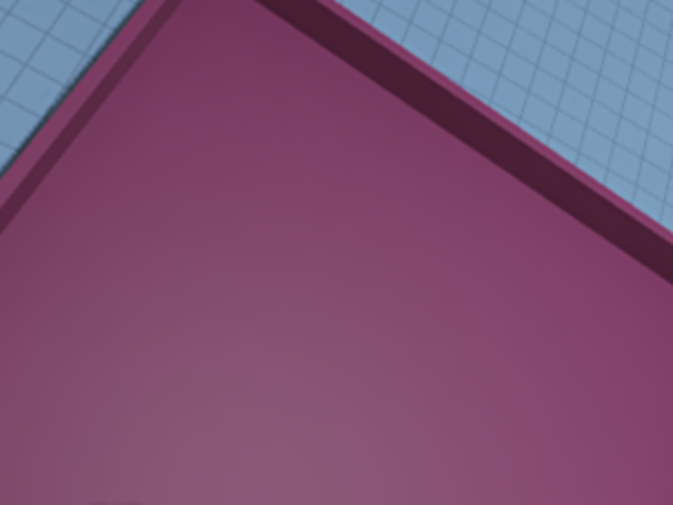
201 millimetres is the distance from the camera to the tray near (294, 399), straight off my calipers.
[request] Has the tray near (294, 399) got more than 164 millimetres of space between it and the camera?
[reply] Yes.
